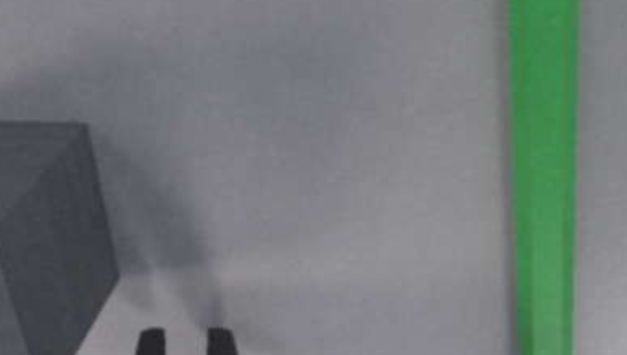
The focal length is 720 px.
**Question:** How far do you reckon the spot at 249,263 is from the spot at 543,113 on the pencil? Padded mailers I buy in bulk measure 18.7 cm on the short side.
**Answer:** About 4.9 cm.

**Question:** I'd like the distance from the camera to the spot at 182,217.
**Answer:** About 11.2 cm.

